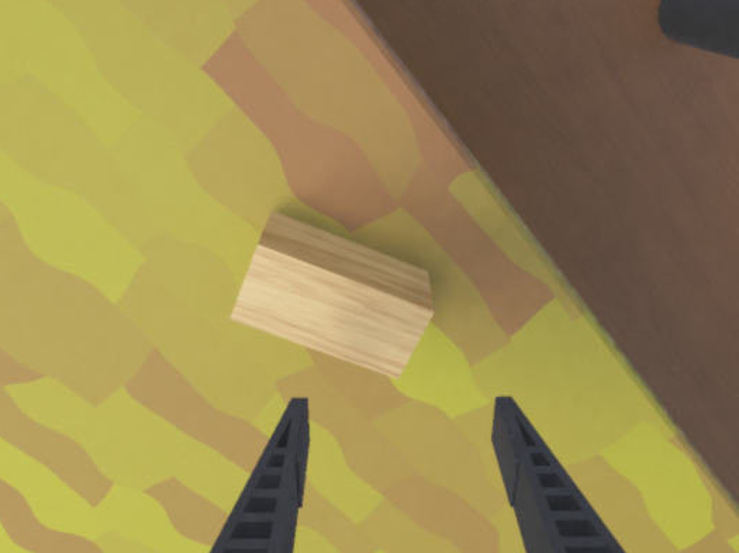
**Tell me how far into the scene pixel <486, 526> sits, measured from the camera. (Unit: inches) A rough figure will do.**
12

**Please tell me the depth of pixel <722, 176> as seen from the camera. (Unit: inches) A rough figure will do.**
38

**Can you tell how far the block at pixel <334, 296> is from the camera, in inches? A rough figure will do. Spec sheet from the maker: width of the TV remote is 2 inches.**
8

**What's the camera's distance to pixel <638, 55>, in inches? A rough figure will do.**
35

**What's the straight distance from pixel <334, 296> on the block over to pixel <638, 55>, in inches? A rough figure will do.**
34

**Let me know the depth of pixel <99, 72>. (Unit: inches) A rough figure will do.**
8

